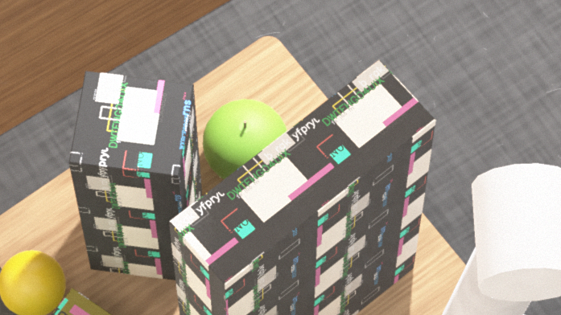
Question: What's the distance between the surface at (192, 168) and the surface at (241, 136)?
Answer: 0.09 meters

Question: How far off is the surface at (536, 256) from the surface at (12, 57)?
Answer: 1.03 meters

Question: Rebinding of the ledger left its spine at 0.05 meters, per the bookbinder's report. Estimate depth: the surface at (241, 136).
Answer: 1.87 meters

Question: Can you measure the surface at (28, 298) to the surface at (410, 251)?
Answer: 0.28 meters

